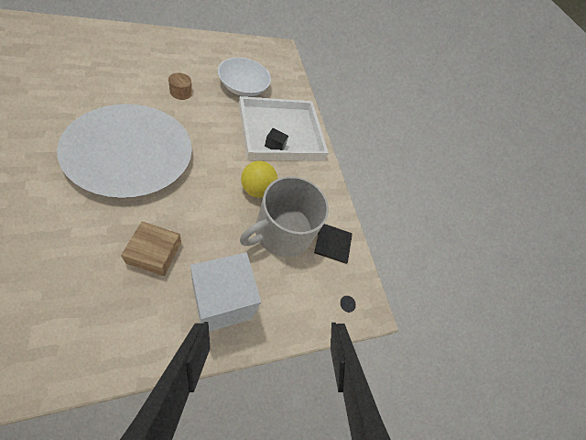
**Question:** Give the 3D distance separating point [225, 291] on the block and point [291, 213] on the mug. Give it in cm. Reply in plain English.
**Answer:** That's roughly 19.8 centimetres.

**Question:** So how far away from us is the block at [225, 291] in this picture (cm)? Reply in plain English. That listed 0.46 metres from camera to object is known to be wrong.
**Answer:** Its depth is about 32.5 centimetres.

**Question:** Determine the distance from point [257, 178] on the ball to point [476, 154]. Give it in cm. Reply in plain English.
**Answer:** approx 201 centimetres

